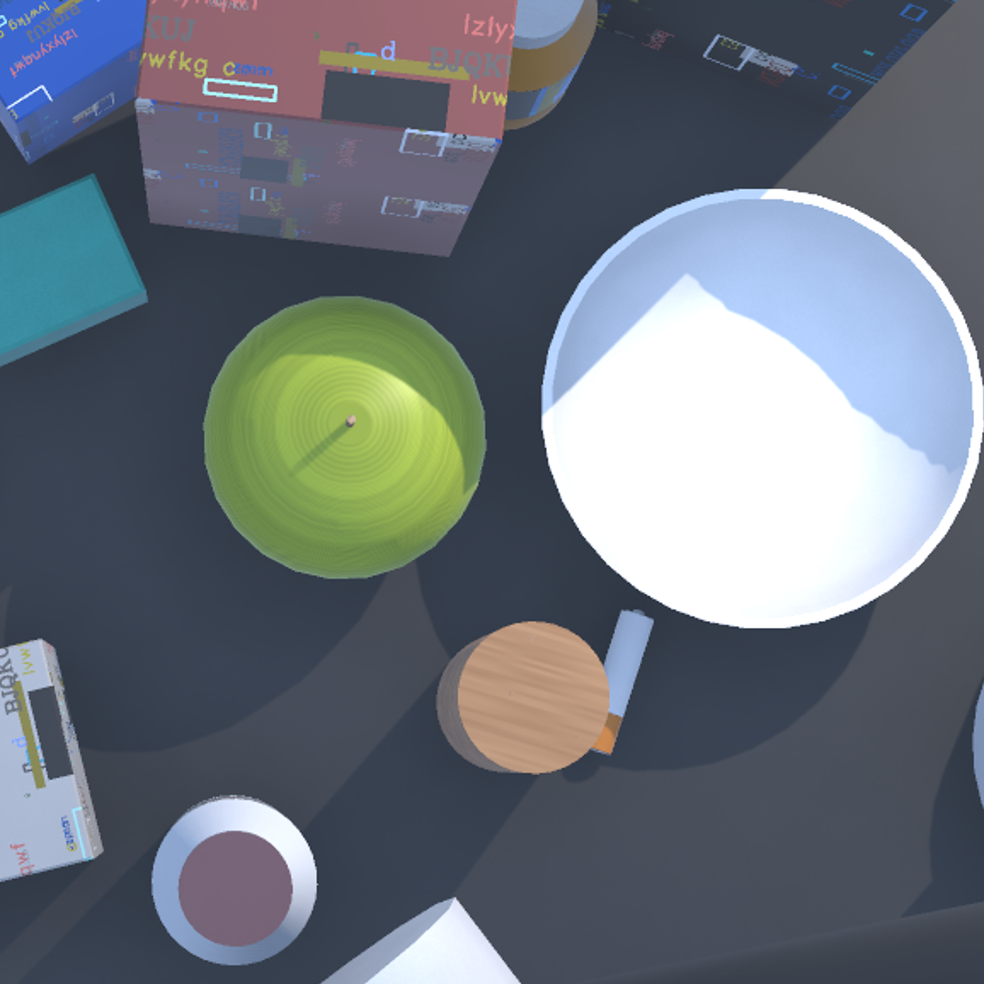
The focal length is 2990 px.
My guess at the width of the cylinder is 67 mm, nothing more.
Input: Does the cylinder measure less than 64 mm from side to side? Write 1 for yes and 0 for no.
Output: 1
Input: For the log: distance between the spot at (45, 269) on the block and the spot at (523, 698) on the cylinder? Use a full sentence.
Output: A straight line from the spot at (45, 269) on the block to the spot at (523, 698) on the cylinder would be 200 mm long.
